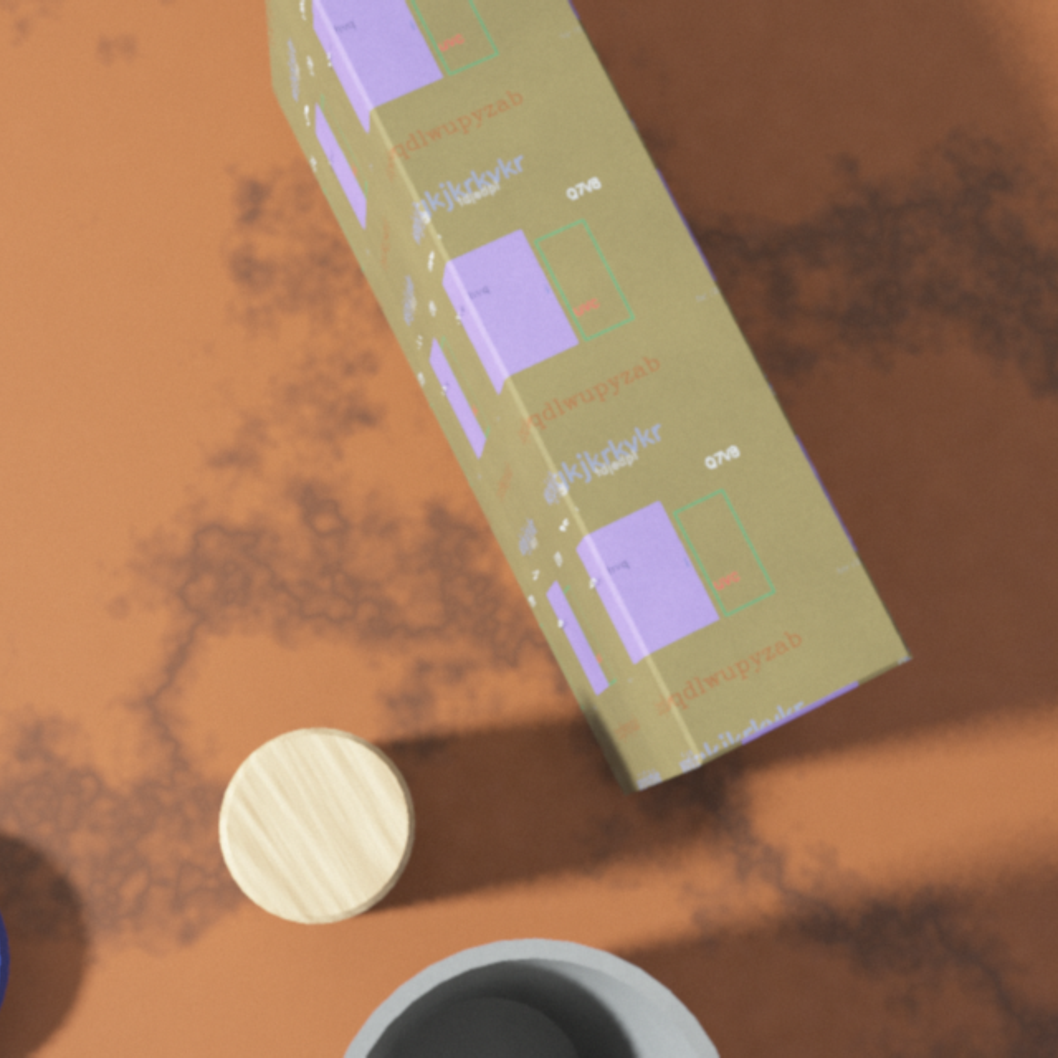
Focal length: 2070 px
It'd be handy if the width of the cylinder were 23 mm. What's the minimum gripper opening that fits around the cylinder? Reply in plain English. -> 34 mm or so.
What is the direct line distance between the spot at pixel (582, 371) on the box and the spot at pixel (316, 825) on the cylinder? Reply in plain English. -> roughly 93 mm
